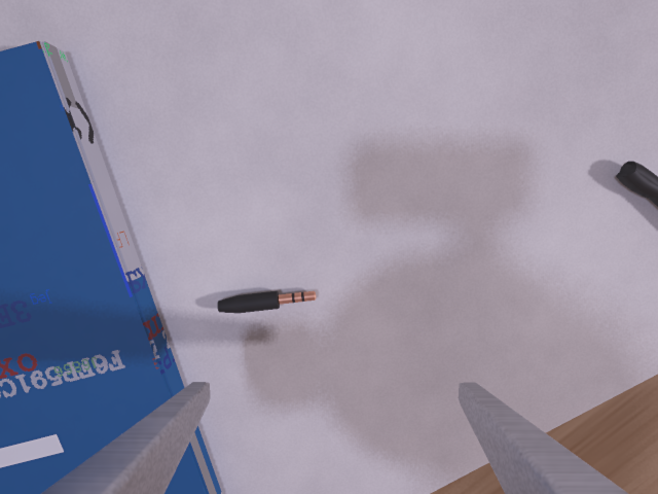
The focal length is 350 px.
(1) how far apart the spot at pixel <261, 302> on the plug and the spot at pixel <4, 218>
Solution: 9 centimeters.
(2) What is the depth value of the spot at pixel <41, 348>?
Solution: 12 centimeters.
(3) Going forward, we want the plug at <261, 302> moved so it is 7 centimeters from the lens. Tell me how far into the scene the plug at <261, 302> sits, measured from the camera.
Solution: 13 centimeters.
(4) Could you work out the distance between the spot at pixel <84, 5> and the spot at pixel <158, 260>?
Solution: 9 centimeters.
